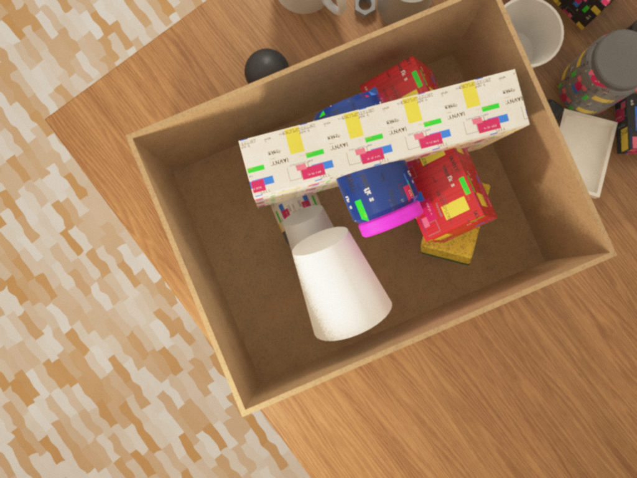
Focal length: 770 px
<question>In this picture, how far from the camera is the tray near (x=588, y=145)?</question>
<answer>I'd say 983mm.</answer>
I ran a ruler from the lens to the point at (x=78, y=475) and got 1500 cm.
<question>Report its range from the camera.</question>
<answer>About 1546mm, going by the photo. Is 1500 cm a typo?</answer>
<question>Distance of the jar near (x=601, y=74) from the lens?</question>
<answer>Around 862mm.</answer>
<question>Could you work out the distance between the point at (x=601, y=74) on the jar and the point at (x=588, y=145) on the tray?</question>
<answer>Roughly 140mm in a straight line.</answer>
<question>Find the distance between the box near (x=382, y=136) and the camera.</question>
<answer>Depth: 745mm.</answer>
